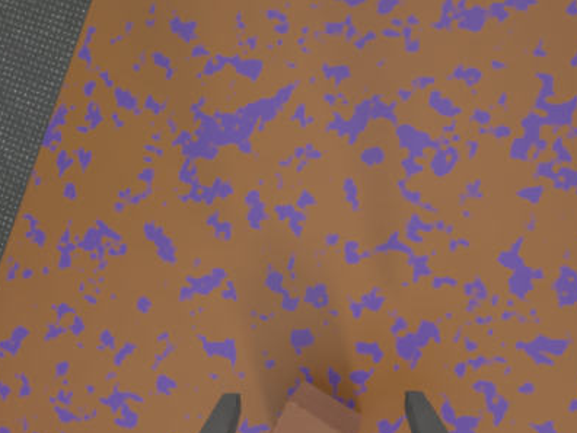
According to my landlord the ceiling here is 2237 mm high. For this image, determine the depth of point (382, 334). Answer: 173 mm.
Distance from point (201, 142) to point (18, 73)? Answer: 1352 mm.
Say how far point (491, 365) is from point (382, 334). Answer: 45 mm.
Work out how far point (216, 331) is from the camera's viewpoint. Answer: 192 mm.
